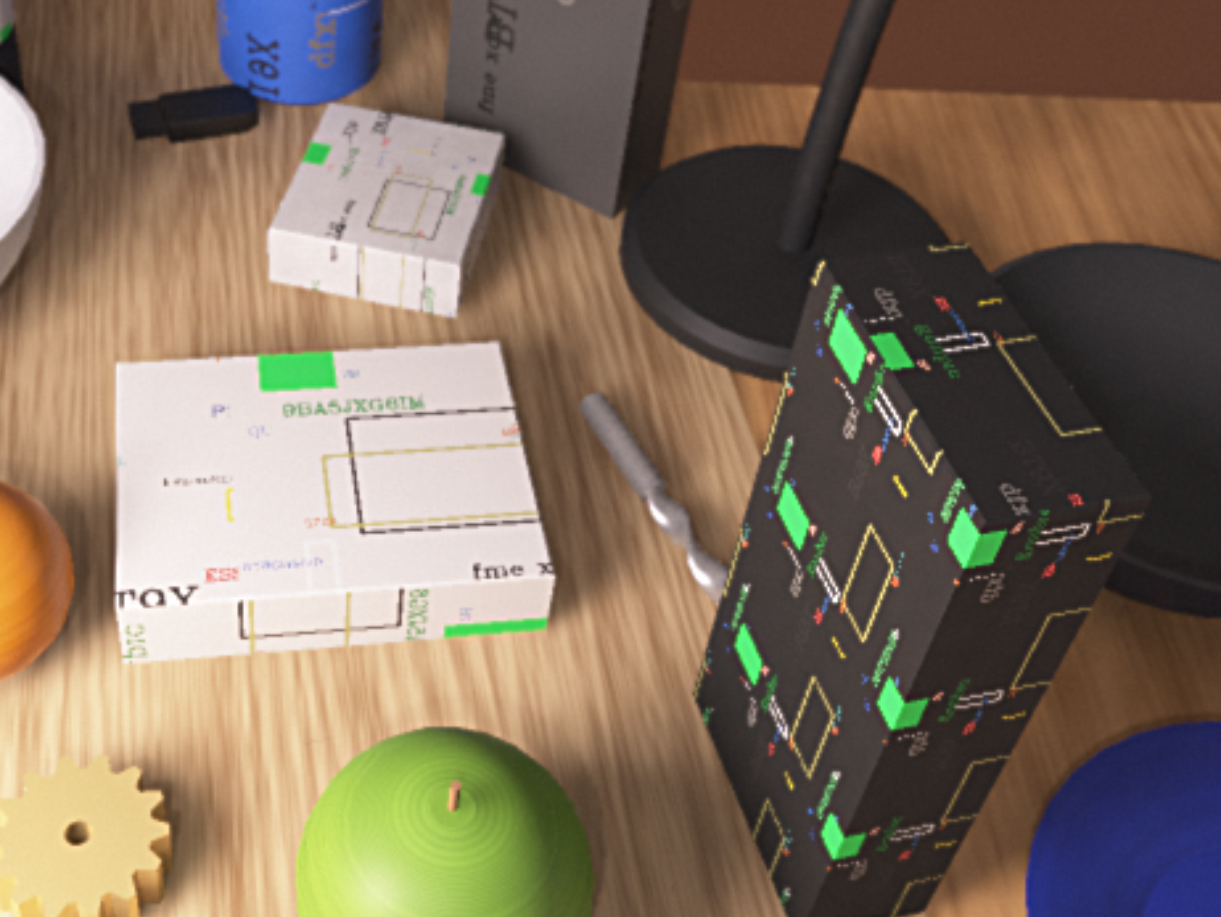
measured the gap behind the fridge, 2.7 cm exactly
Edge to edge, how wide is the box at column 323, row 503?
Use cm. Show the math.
Distance from the camera ≈ 53.3 cm
Edges: (117, 513), (531, 490)
Apparent size = sqrt((531 - 117)^2 + (513 - 490)^2) = 415 px
Focal length ≈ 1660 px
Physical size = distance from the camera * apparent size / focal length = 53.3 * 415 / 1660 = 13.3 cm
